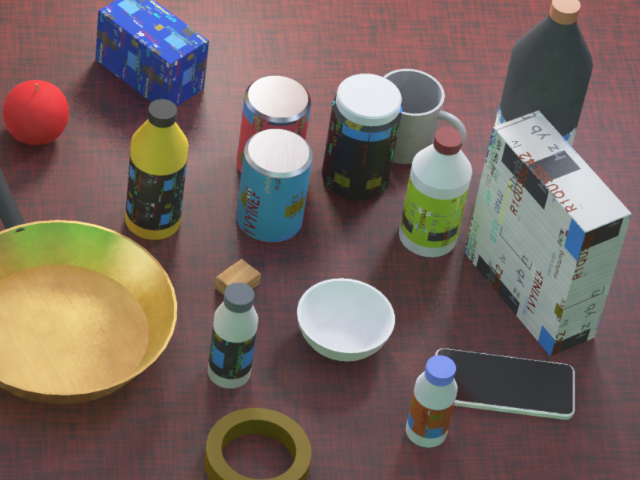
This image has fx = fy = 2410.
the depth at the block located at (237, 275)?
8.5 ft

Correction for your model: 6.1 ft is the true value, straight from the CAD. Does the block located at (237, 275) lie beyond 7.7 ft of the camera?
No

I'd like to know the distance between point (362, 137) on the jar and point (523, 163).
0.5 ft

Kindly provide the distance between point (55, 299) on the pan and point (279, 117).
0.7 ft

